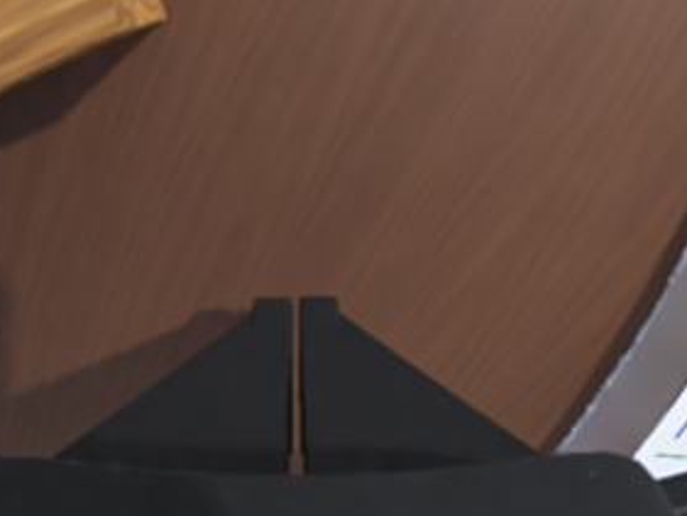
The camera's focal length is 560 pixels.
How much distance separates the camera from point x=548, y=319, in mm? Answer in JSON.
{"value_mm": 129}
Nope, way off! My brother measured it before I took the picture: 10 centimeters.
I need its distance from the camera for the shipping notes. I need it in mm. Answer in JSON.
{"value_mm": 100}
